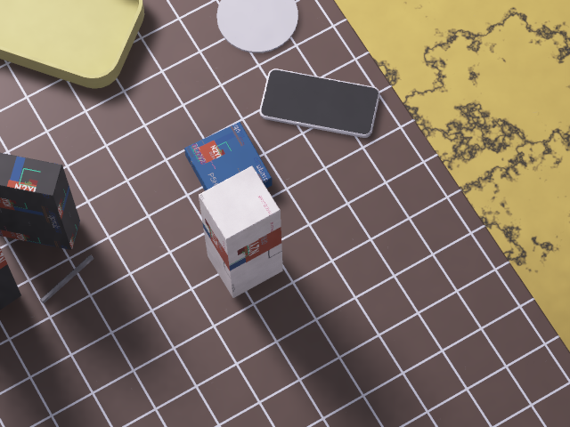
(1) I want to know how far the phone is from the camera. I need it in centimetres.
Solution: The camera is 233 centimetres from the phone.
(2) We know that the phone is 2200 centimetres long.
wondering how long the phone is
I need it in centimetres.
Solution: That 2200 centimetres doesn't fit this picture. I'd estimate 14 centimetres.
